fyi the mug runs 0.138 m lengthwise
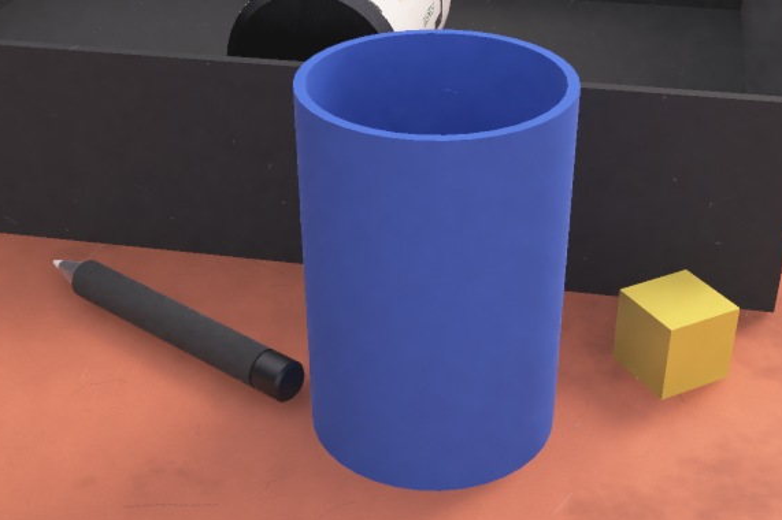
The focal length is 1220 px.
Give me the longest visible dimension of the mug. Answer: 0.138 m
